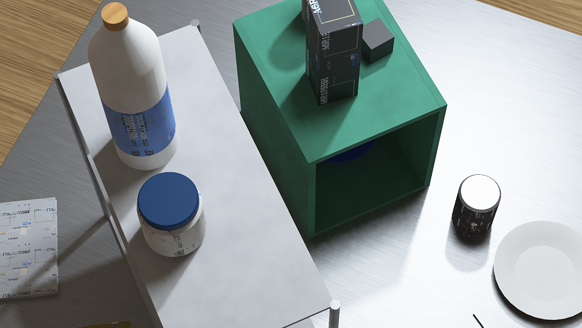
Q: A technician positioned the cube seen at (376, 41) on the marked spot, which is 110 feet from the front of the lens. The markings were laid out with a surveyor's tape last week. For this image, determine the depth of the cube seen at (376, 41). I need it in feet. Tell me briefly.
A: Roughly 6 feet. The 110 feet figure must have the wrong number or unit.
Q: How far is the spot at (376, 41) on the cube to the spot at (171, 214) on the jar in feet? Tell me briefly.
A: roughly 1.8 feet
